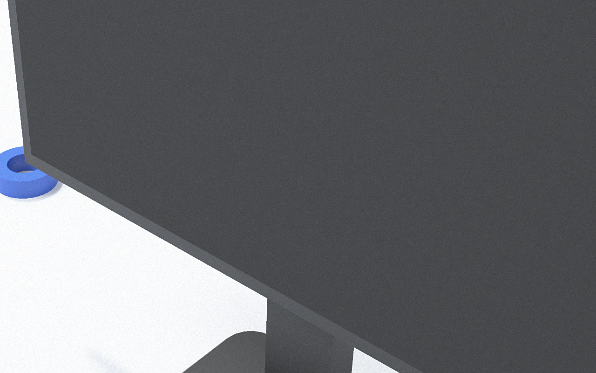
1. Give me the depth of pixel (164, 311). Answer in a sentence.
The z-distance from the camera to pixel (164, 311) is 955 mm.
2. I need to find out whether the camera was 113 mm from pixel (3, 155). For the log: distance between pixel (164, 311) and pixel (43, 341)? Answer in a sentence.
The direct distance between pixel (164, 311) and pixel (43, 341) works out to 99 mm.
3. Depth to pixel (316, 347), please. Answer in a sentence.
The distance from the camera to pixel (316, 347) is 763 mm.
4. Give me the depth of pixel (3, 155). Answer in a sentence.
The camera is separated from pixel (3, 155) by 1095 mm.
